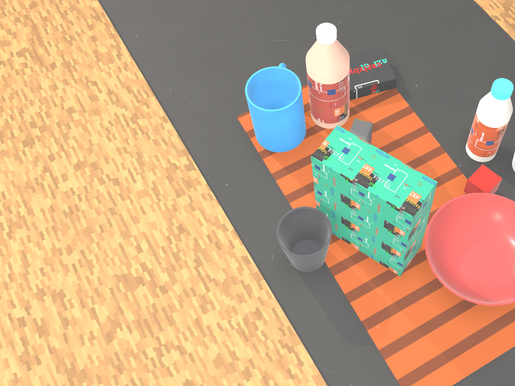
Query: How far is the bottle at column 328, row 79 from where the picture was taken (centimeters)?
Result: approximately 92.3 centimeters
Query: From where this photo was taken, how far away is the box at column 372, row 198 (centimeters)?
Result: approximately 76.2 centimeters
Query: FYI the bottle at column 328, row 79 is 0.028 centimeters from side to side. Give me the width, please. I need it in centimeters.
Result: 0.028 centimeters can't be right. It looks like about 6.5 centimeters.
